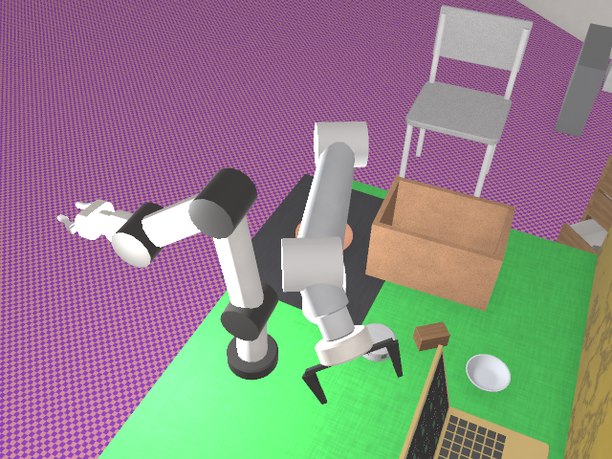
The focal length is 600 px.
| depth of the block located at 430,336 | 1.32 m |
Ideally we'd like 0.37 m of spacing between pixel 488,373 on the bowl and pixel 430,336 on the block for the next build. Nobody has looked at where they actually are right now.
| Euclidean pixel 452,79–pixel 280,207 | 2.73 m |
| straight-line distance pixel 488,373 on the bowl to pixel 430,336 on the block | 0.14 m |
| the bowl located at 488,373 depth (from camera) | 1.3 m |
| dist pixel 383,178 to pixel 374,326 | 1.96 m |
